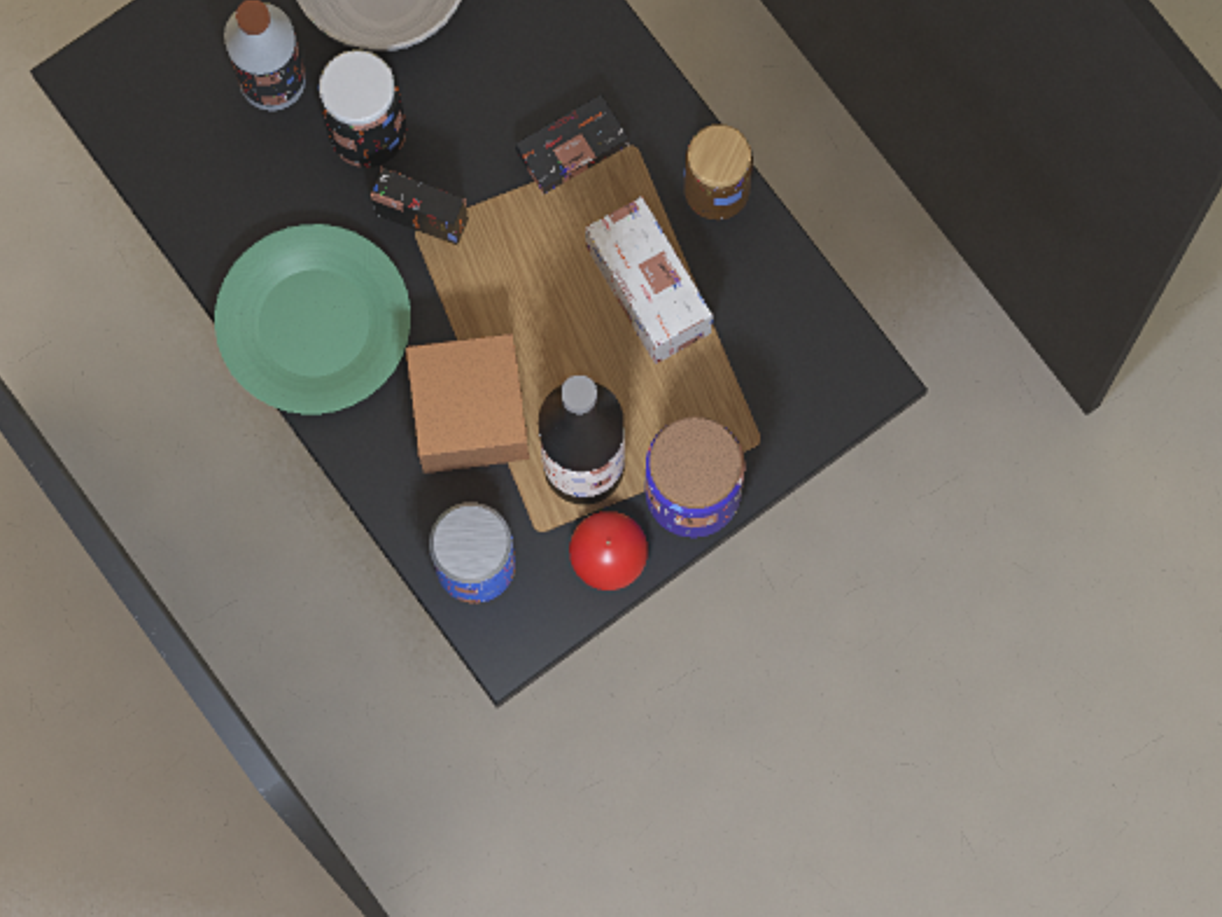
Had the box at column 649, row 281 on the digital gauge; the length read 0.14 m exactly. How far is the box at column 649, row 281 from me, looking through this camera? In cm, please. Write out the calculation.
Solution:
True size ≈ 14.0 cm (your figure)
Endpoints: (610, 215), (687, 346)
Size in the image = sqrt((687 - 610)^2 + (346 - 215)^2) = 152 px
Focal length ≈ 3640 px
Depth = focal length * true size / size in the image = 3640 * 14.0 / 152 = 335.3 cm
